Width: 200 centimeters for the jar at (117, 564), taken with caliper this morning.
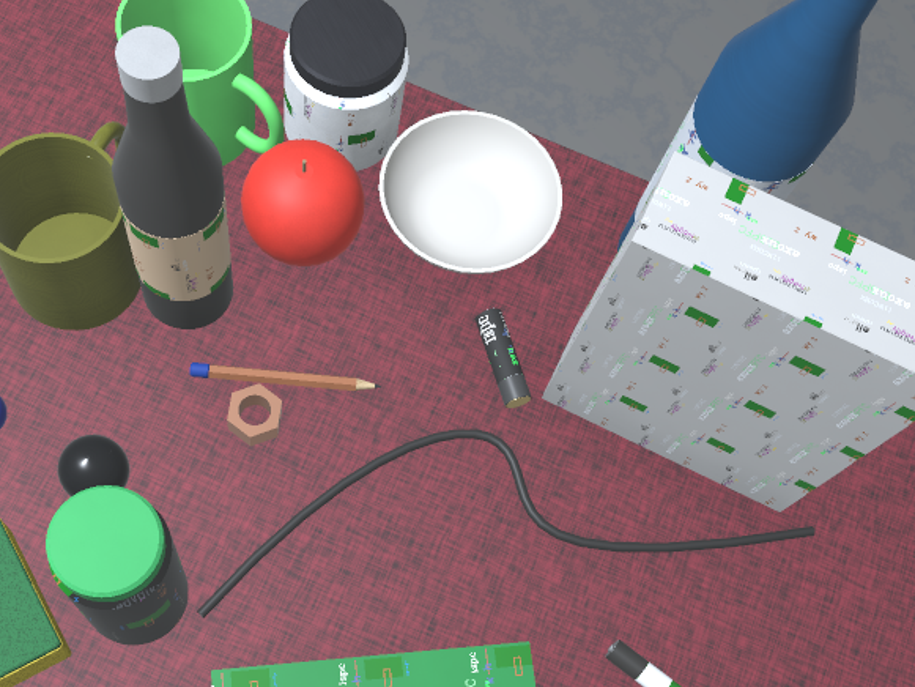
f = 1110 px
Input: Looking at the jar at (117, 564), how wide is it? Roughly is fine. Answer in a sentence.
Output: It looks closer to 6 centimeters, so I'd double-check that 200 centimeters.
